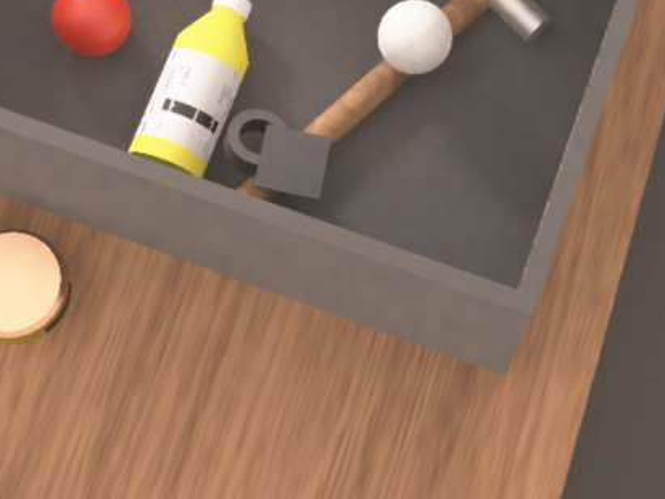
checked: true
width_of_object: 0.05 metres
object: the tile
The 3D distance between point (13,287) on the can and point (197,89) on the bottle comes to 0.21 metres.
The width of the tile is 0.05 metres.
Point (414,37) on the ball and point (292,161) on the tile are 0.14 metres apart.
